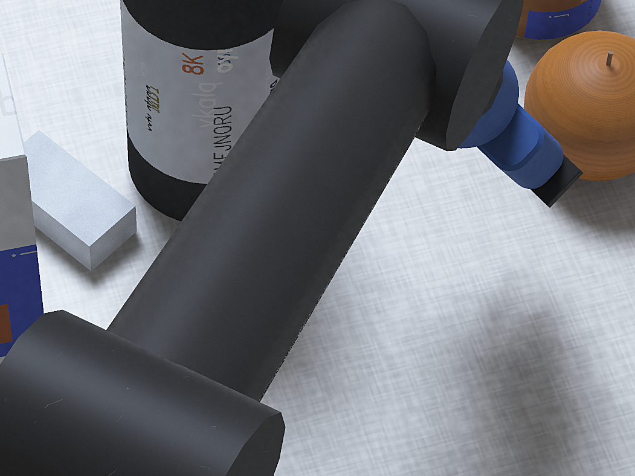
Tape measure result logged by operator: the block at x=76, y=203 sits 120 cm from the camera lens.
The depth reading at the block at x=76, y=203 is 120 cm.
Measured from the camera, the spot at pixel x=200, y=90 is 113 cm away.
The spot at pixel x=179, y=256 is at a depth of 81 cm.
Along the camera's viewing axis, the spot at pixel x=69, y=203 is 120 cm out.
